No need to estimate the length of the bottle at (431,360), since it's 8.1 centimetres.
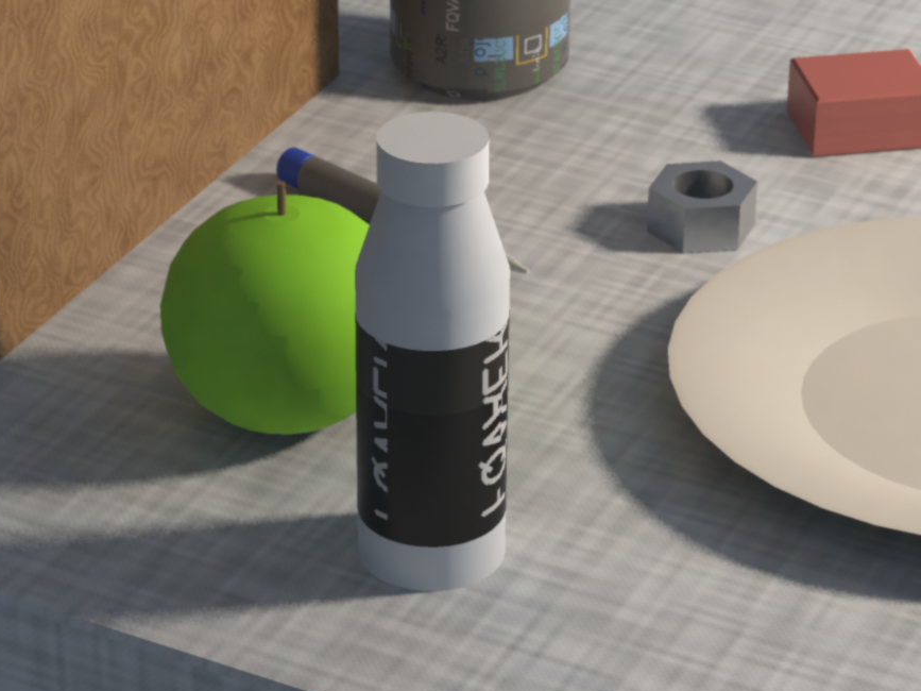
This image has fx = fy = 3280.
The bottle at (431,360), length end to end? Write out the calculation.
Actual span ≈ 8.1 cm, as given
There's nothing to calculate: the length is 8.1 cm.
